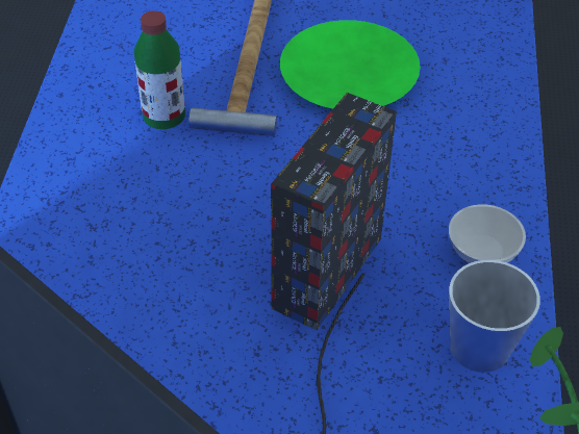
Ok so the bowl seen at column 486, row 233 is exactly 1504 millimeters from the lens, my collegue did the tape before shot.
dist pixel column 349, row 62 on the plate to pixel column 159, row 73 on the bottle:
368 millimeters
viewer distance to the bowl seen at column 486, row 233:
1504 millimeters
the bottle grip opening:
71 millimeters
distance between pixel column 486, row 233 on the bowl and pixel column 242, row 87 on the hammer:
478 millimeters
